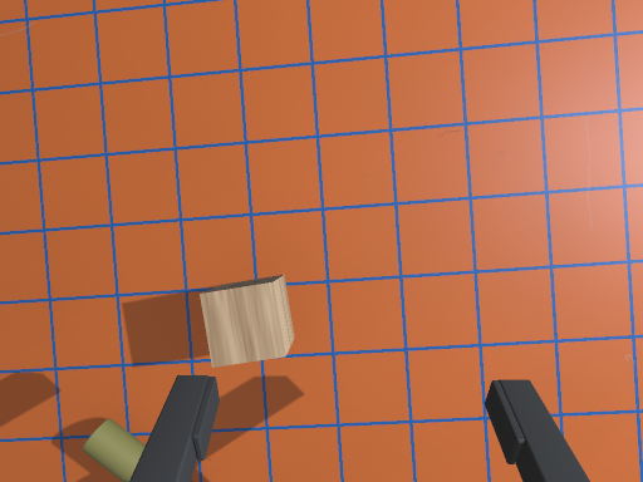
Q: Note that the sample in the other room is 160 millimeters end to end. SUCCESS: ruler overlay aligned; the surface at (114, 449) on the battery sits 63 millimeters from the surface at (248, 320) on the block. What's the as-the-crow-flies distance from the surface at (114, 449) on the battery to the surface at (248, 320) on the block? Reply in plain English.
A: 63 millimeters
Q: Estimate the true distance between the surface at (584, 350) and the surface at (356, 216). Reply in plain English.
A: I get 84 millimeters.
